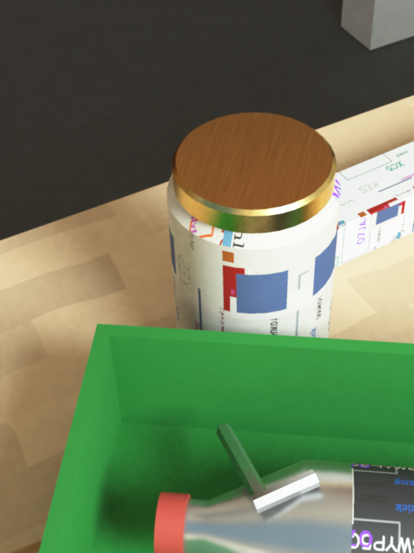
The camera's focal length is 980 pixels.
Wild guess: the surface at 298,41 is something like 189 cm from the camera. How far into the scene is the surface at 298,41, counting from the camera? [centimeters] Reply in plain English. Roughly 230.6 cm.
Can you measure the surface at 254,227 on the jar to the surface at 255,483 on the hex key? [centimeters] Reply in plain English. It's about 11.8 cm.
